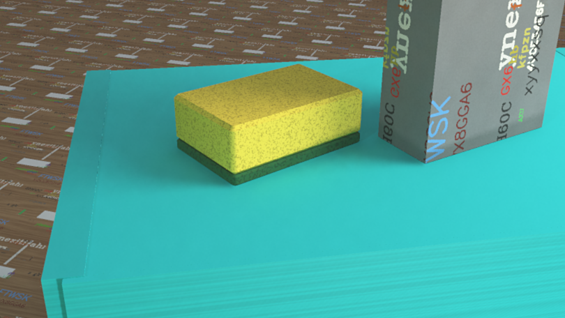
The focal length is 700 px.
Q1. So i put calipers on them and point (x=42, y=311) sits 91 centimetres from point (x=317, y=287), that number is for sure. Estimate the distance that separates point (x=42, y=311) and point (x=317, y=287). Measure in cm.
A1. 91

